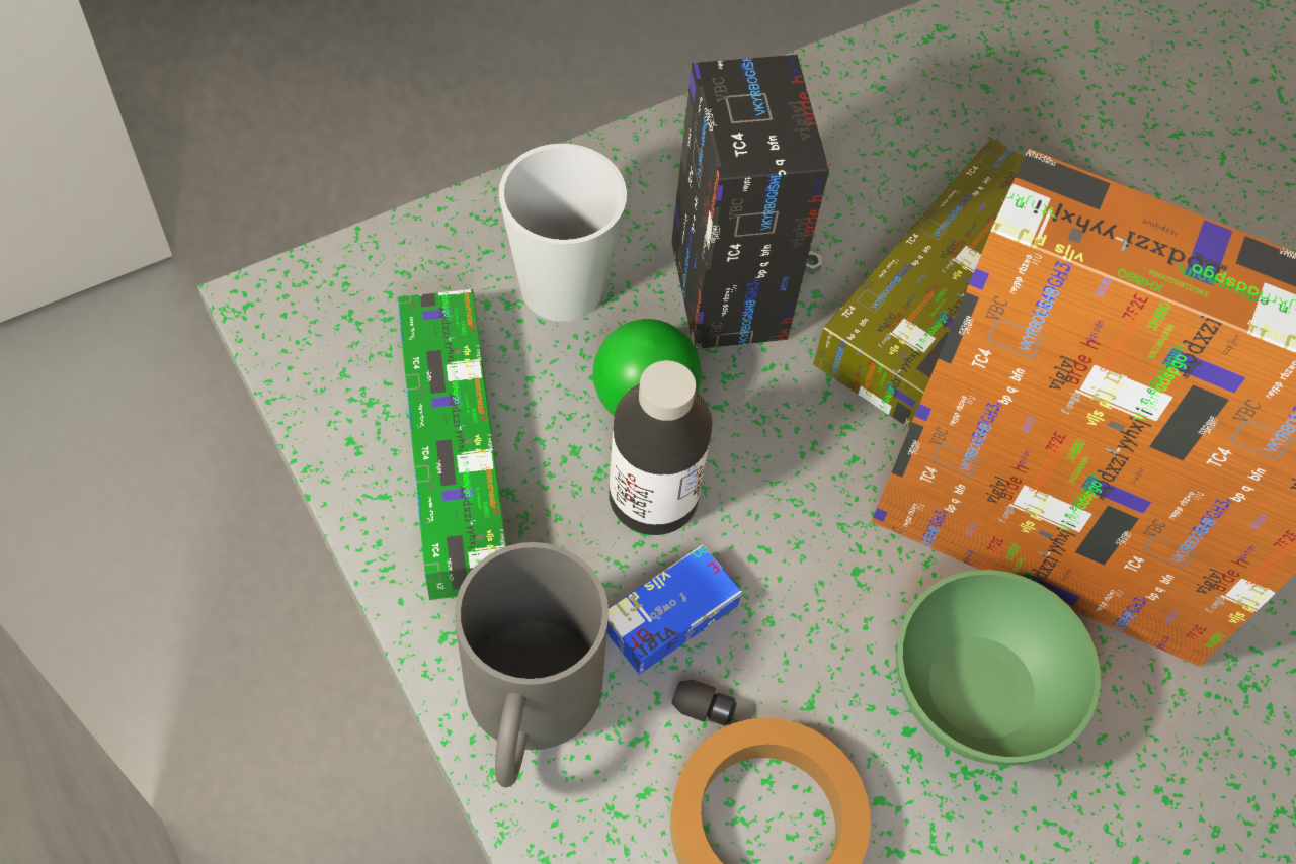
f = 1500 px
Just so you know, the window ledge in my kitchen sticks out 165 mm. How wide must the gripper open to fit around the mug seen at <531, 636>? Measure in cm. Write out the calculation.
Depth: about 76.4 cm
Endpoints: (463, 672), (605, 652)
Span in the image = sqrt((605 - 463)^2 + (672 - 652)^2) = 143 px
Physical span = depth * span in the image / focal length = 76.4 * 143 / 1500 = 7.3 cm
